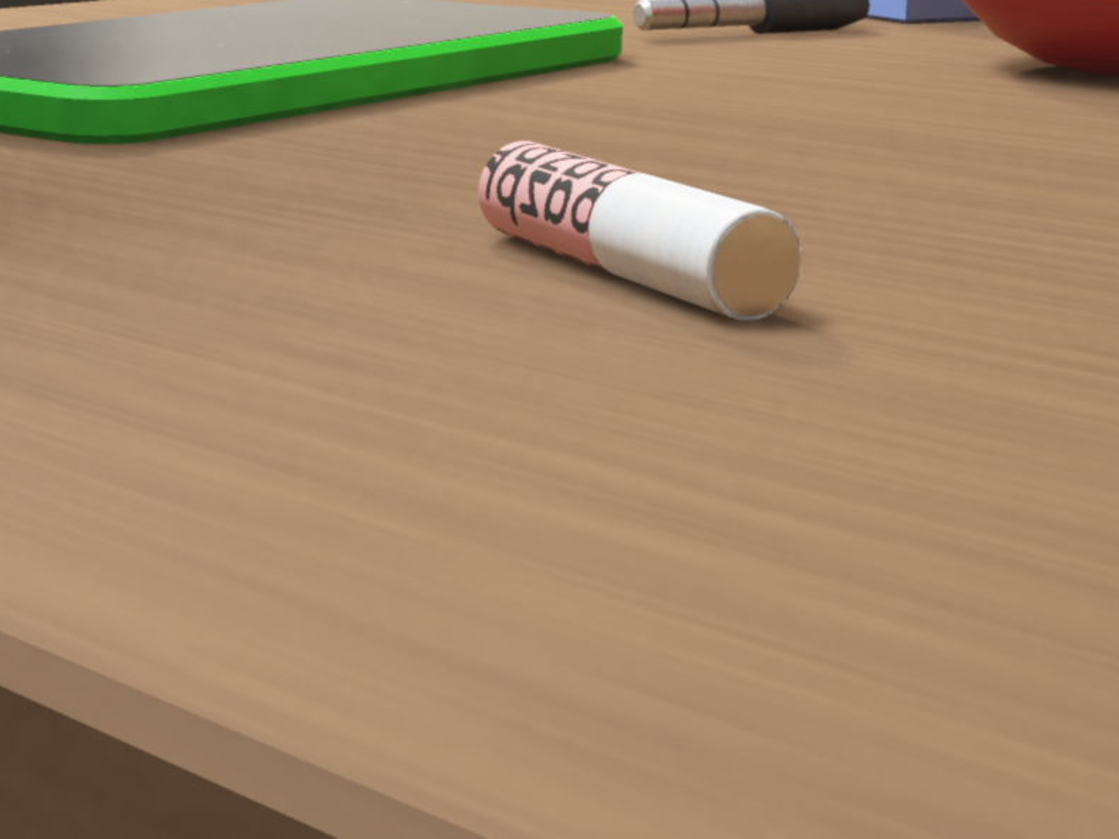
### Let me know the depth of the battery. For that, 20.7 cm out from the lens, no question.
20.7 cm

